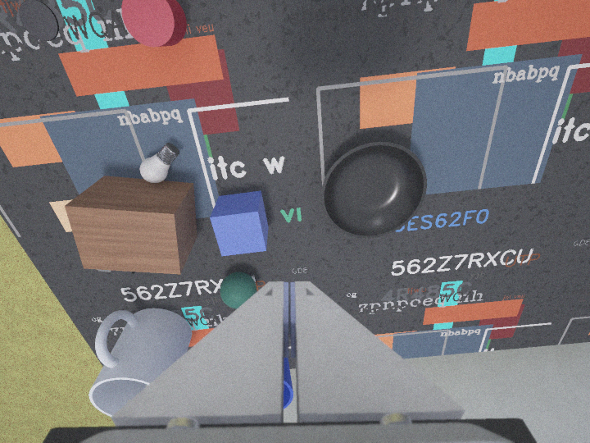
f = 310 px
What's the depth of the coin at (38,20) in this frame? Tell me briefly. The distance from the camera to the coin at (38,20) is 8.9in.
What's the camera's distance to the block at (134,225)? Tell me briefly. Relative to the camera, the block at (134,225) sits at a depth of 9.8in.
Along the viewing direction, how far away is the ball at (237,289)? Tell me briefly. Measured from the camera, the ball at (237,289) is 12.8in away.
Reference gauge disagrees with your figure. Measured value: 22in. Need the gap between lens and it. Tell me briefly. The range from the camera to the ball at (237,289) is 22in.
